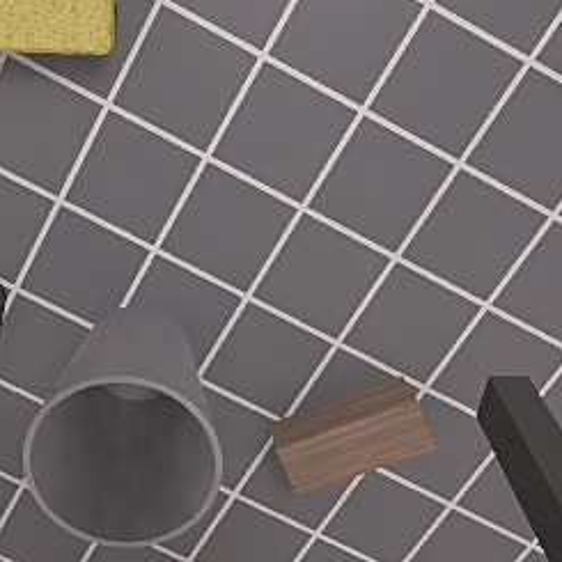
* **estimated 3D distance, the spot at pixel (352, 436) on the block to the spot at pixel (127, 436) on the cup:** 11.7cm
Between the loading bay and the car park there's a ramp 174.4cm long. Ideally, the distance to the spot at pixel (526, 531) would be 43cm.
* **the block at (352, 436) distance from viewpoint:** 38.7cm
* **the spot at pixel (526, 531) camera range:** 45.6cm
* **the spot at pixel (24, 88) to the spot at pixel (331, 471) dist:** 25.6cm
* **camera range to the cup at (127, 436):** 36.3cm
